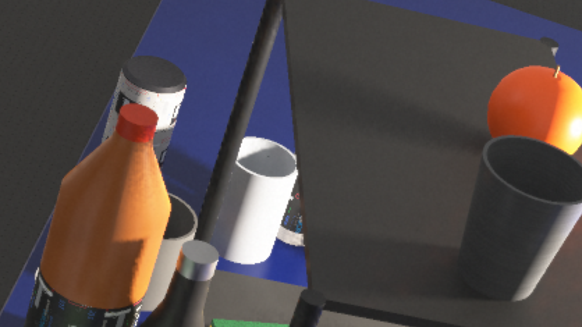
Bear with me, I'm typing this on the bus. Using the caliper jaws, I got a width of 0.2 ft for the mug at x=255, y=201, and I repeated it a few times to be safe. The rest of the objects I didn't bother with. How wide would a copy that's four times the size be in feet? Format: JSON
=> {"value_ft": 0.8}
